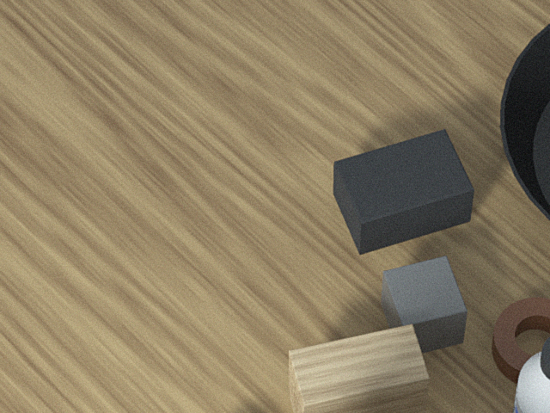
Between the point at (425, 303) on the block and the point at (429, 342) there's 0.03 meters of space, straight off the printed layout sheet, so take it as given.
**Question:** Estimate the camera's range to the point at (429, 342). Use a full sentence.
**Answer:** Seen from the camera, the point at (429, 342) lies at a depth of 1.33 meters.

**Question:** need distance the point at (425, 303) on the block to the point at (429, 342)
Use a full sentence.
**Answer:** Between the point at (425, 303) on the block and the point at (429, 342), the distance is 0.03 meters.

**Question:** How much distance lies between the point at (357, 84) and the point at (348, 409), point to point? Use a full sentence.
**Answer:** Going straight from the point at (357, 84) to the point at (348, 409) covers 0.27 meters.

